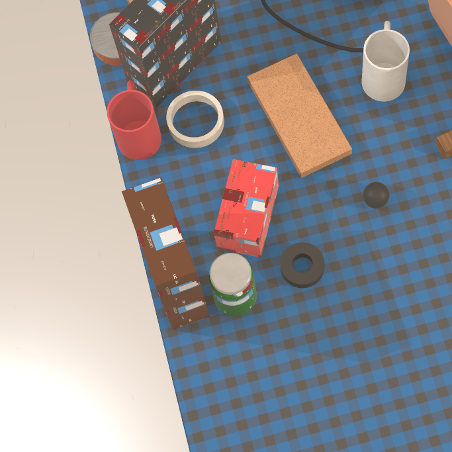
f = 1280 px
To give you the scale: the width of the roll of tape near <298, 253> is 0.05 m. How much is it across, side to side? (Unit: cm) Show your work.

Physical size = 5.0 cm (as stated)
Answer: 5.0 cm
